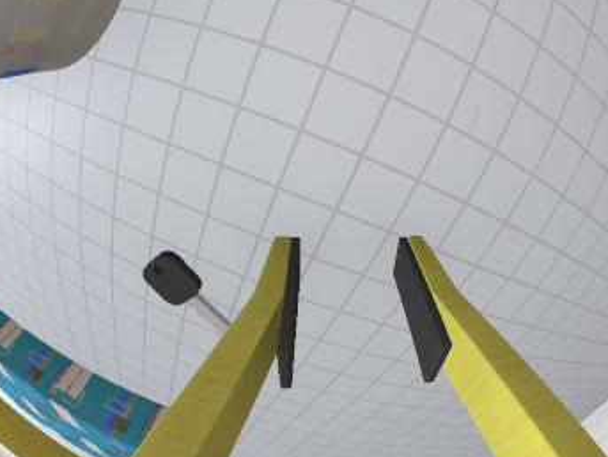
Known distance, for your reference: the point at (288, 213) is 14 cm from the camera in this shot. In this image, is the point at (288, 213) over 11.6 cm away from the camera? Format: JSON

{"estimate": true}

